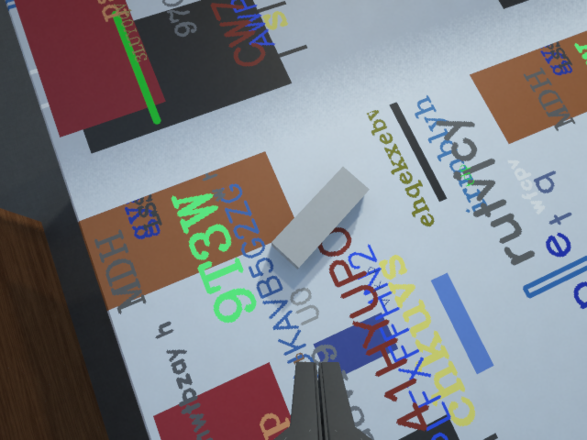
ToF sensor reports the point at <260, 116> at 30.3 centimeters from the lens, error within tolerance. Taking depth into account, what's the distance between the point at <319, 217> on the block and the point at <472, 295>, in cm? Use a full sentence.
The distance from the point at <319, 217> on the block to the point at <472, 295> is 13.4 centimeters.
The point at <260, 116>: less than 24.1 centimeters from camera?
No
